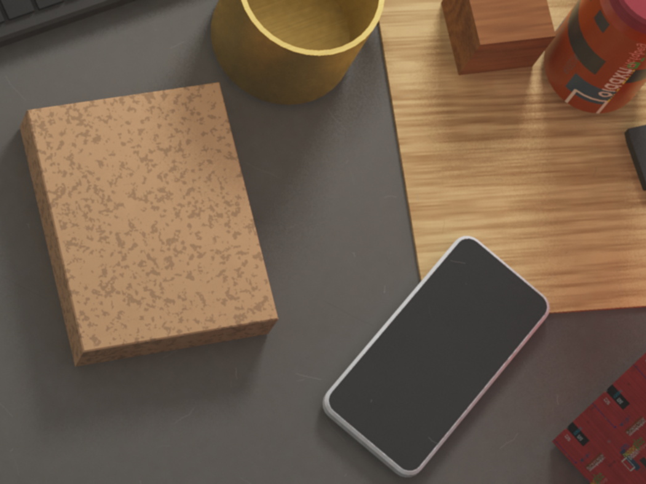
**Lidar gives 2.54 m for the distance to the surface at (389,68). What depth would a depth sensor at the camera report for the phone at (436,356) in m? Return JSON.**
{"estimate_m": 2.46}

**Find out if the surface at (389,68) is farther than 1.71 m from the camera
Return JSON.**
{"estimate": true}

